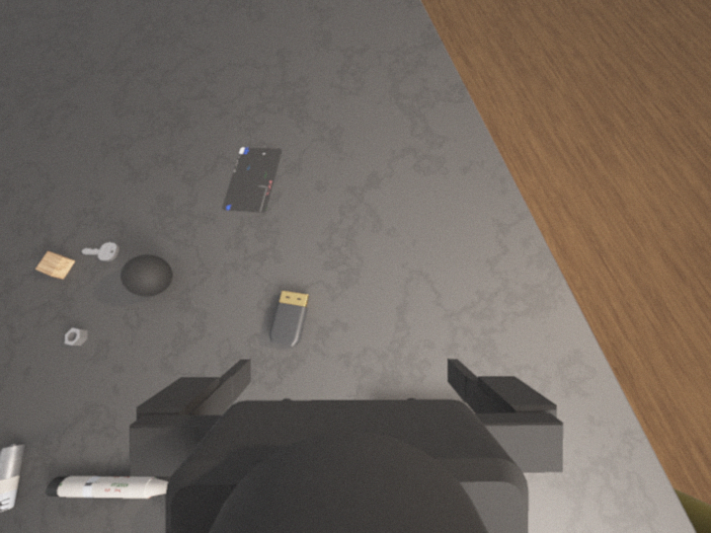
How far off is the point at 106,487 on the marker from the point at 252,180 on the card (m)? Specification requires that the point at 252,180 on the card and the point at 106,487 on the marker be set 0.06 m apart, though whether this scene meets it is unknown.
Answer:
0.314
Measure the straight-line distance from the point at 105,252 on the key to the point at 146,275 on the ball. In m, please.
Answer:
0.108
